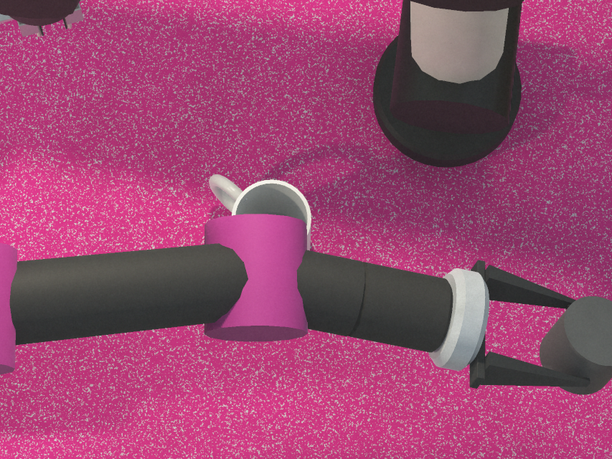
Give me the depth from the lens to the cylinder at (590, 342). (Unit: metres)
around 1.49 m

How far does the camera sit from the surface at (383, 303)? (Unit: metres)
around 1.46 m

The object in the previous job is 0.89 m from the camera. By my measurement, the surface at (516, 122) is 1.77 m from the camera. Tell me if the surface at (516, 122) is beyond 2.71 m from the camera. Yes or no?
no

